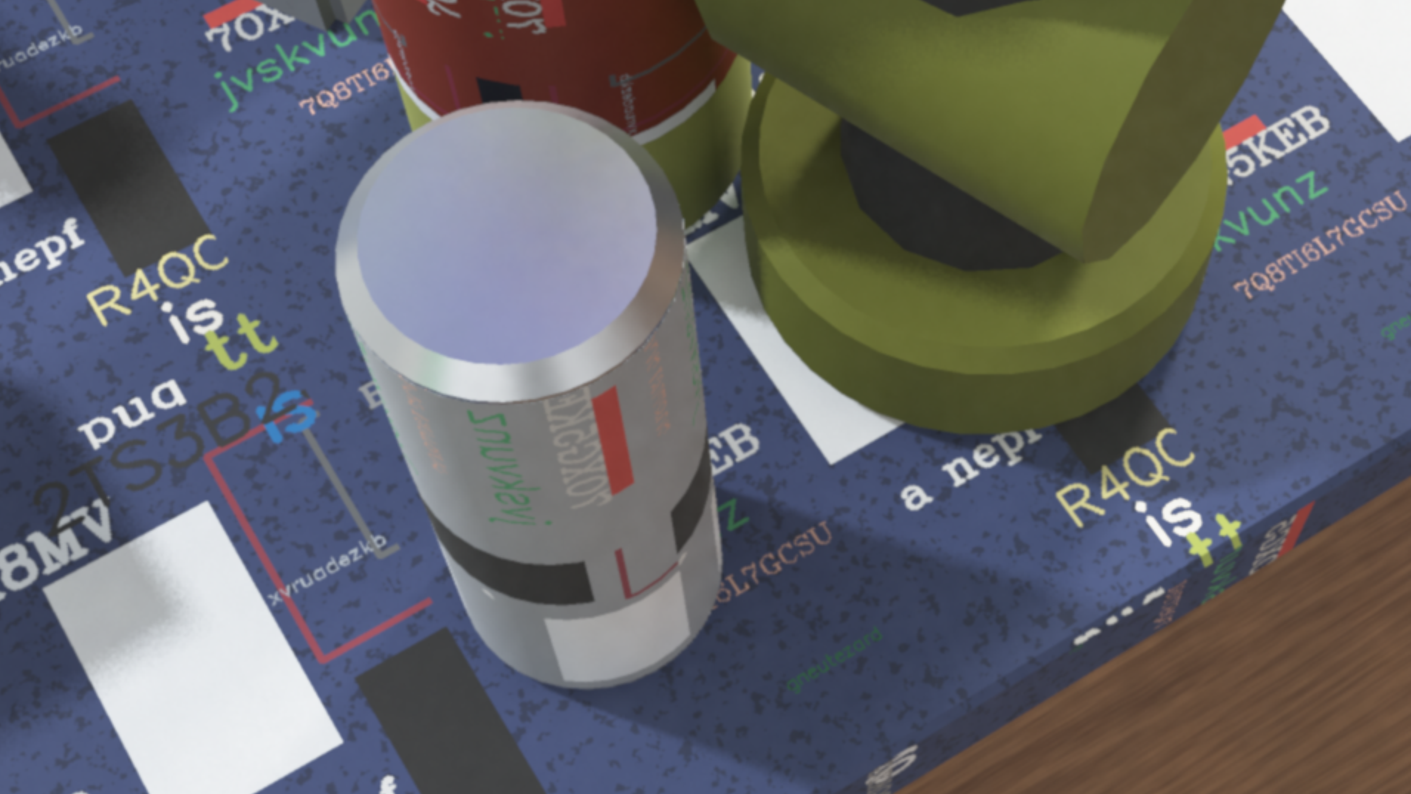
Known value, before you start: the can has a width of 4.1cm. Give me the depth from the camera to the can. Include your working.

Physical size ≈ 4.1 cm (your figure)
Opposite edges: (403, 452), (697, 335)
Apparent size = √((697 - 403)² + (452 - 335)²) = 316 px
Focal length ≈ 2220 px
Distance = focal length × physical size / apparent size = 2220 × 4.1 / 316 = 28.8 cm
